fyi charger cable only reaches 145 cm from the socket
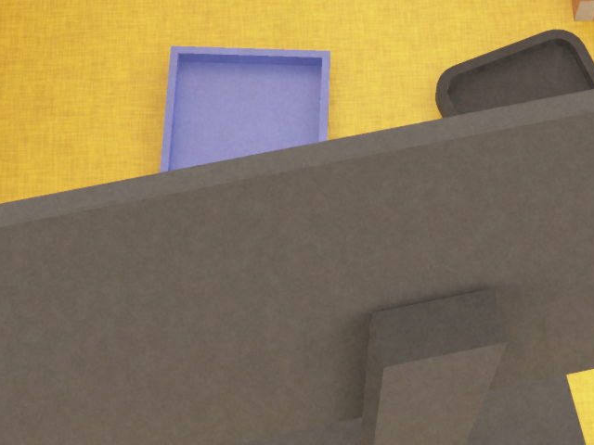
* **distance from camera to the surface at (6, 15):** 98 cm.
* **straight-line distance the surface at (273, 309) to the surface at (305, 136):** 37.7 cm.
